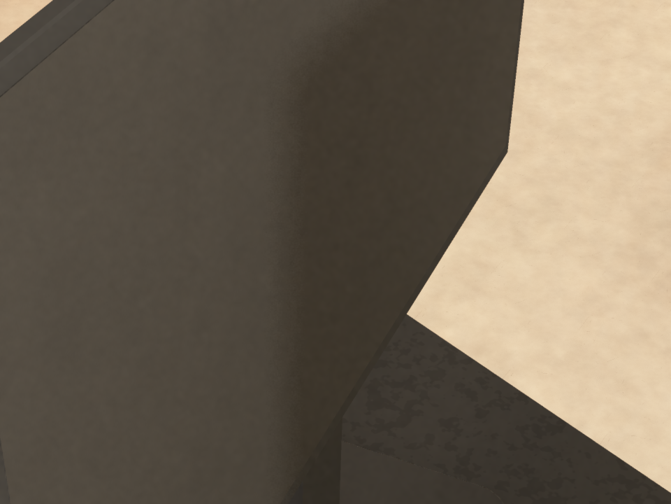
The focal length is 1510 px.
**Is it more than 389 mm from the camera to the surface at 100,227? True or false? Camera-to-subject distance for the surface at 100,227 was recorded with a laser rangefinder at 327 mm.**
false

